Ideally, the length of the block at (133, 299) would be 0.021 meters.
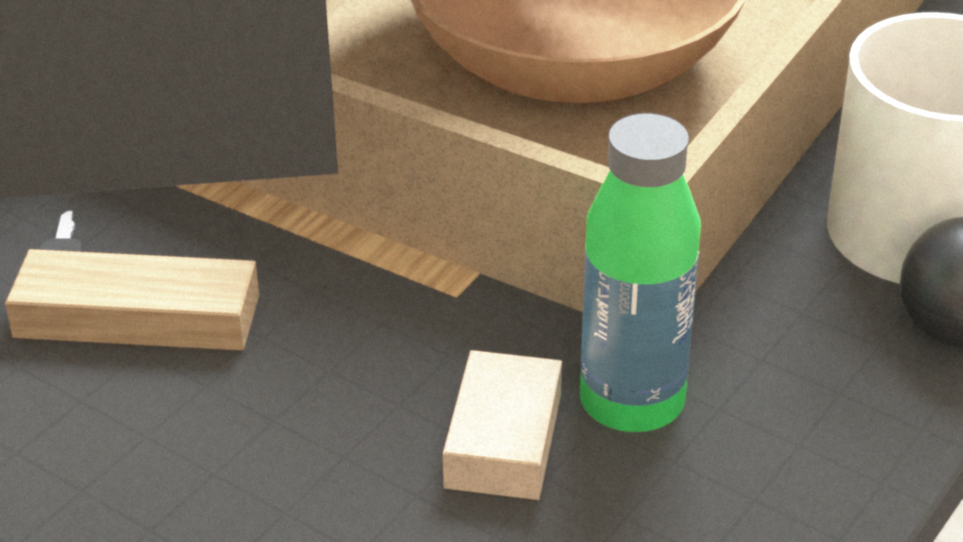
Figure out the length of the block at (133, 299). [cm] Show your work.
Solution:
Depth ≈ 81.1 cm
Opposite edges: (9, 293), (255, 306)
Size in pixels = √((255 - 9)² + (306 - 293)²) = 246 px
Focal length ≈ 1840 px
Actual size = depth × size in pixels / focal length = 81.1 × 246 / 1840 = 10.8 cm
